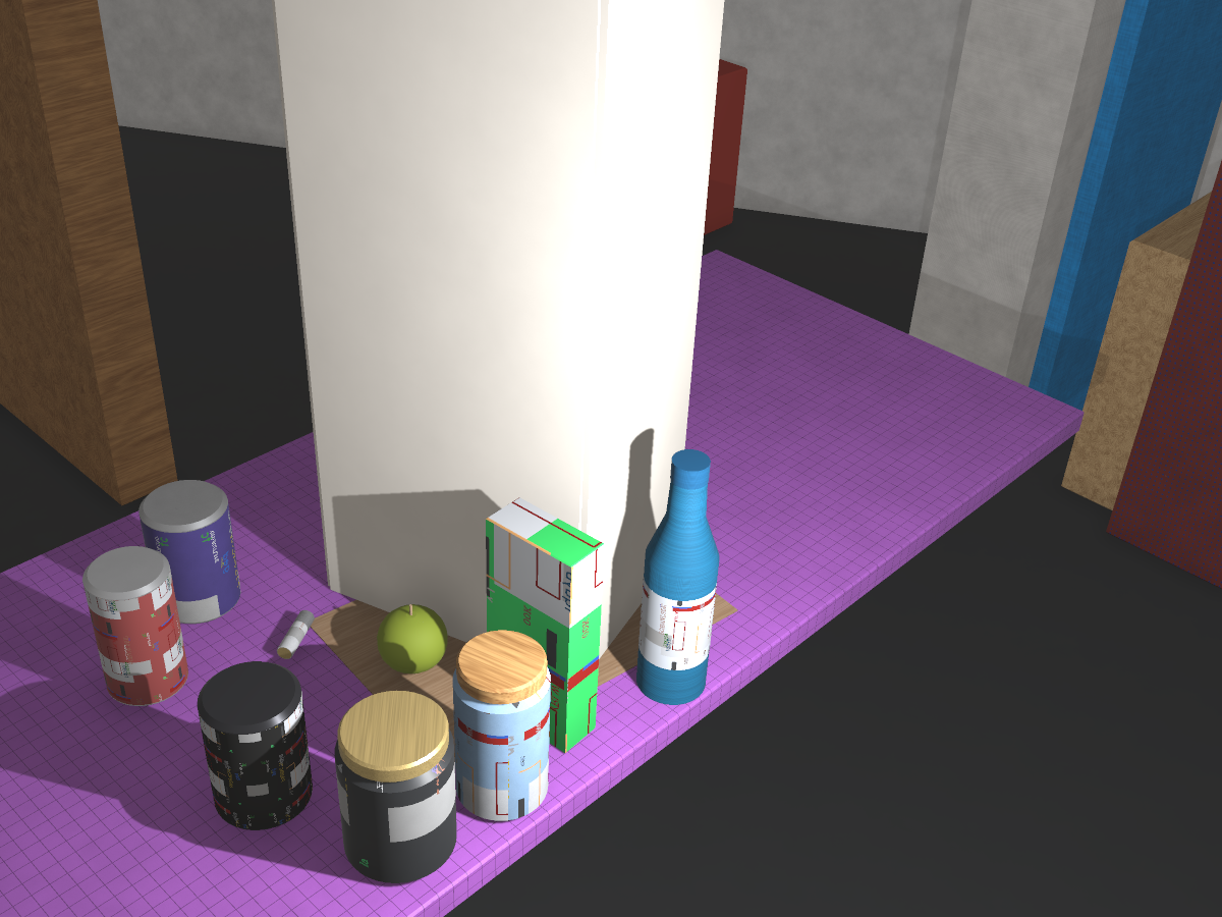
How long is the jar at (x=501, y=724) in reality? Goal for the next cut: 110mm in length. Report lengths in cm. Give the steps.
Distance ≈ 103.0 cm
Opposite edges: (502, 631), (502, 820)
Size in pixels = 820 - 631 = 189 px
Focal length ≈ 1380 px
Real size = distance · size in pixels / focal length = 103.0 · 189 / 1380 = 14.1 cm
